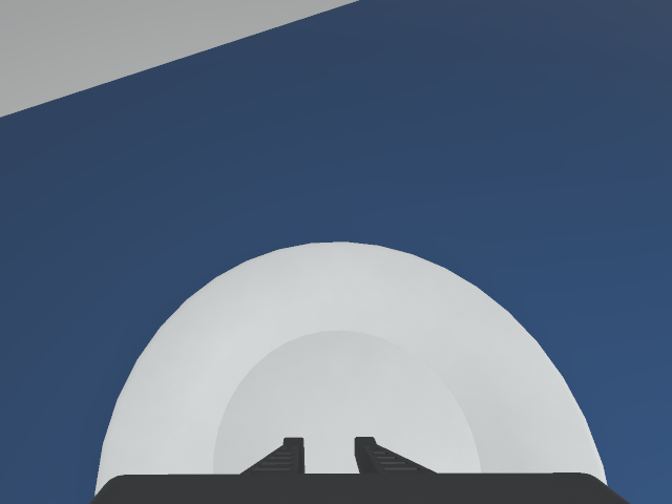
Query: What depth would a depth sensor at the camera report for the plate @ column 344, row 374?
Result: about 24.6 cm
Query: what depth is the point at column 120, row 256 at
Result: about 27.4 cm
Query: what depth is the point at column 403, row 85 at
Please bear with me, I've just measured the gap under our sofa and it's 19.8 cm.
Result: about 38.6 cm
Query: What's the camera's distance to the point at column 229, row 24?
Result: about 149.6 cm
